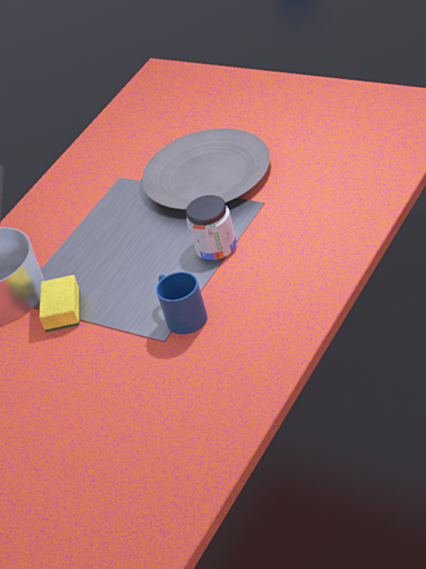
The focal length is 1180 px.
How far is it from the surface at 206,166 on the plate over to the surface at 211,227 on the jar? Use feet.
1
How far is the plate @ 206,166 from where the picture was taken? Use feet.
7.8
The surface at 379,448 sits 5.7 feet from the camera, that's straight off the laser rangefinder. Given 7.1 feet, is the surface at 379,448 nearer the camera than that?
Yes
